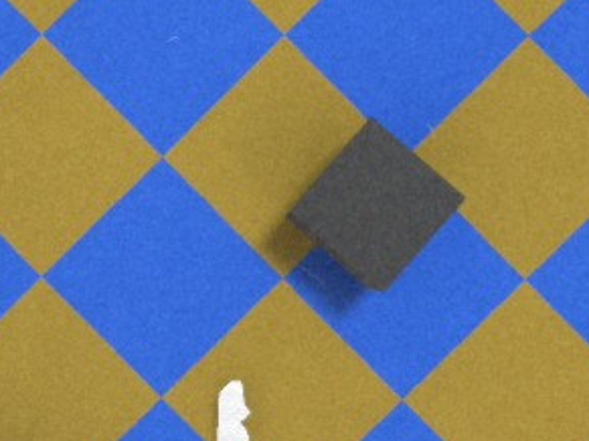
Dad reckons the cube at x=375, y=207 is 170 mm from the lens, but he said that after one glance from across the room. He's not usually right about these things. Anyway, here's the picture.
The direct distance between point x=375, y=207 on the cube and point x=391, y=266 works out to 12 mm.
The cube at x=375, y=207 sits 176 mm from the camera.
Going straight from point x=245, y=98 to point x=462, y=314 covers 71 mm.
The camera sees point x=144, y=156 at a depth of 200 mm.
